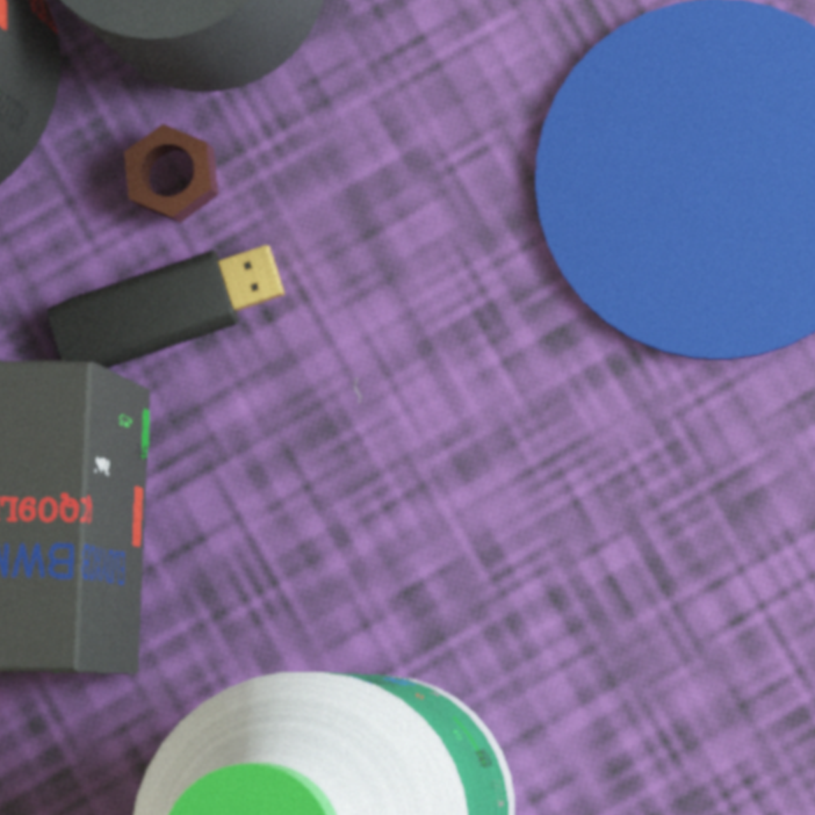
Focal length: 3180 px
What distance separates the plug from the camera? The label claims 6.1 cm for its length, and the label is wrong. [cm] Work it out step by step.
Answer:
Physical size ≈ 5.3 cm
Opposite edges: (56, 344), (276, 269)
Size in pixels = √((276 − 56)² + (344 − 269)²) = 232 px
Distance from the camera = focal length × physical size / size in pixels = 3180 × 5.3 / 232 = 72.6 cm
